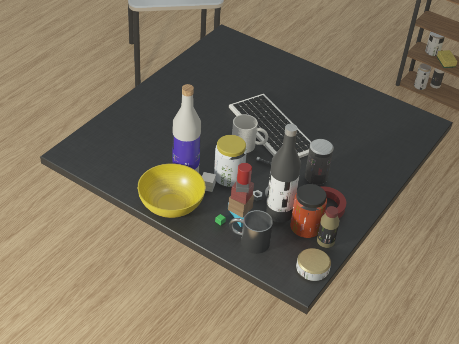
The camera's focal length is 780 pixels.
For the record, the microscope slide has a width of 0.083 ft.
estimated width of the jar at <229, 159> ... 0.3 ft
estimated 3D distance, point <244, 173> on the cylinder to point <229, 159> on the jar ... 0.5 ft
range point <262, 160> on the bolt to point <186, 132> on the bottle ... 1 ft
